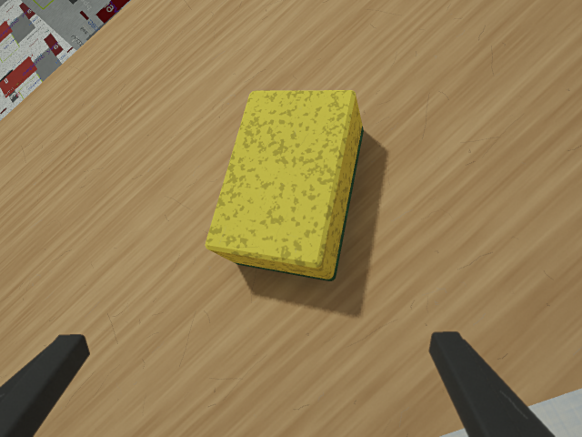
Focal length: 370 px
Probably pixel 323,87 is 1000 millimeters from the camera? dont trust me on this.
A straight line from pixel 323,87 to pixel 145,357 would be 215 millimeters long.
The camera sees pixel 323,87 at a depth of 262 millimeters.
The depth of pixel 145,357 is 233 millimeters.
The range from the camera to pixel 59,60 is 1571 millimeters.
